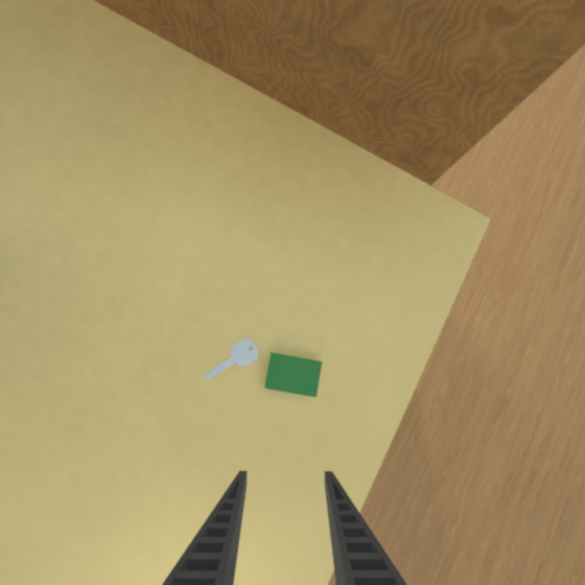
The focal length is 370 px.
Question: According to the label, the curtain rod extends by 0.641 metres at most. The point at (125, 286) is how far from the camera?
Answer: 0.354 metres

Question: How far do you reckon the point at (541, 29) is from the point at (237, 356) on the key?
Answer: 0.52 metres

